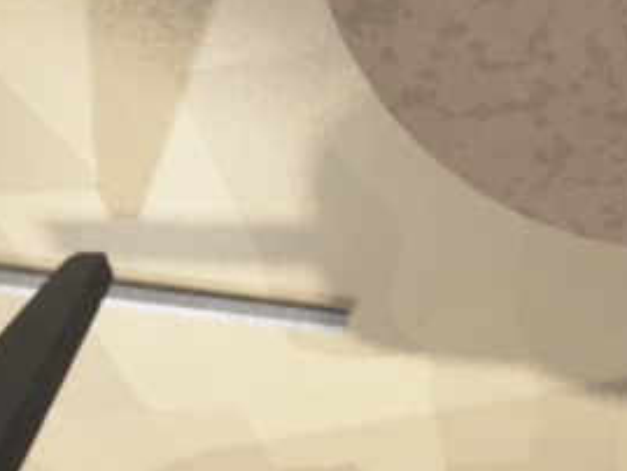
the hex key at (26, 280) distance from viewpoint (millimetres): 115
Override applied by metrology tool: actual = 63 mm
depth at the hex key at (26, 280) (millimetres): 63
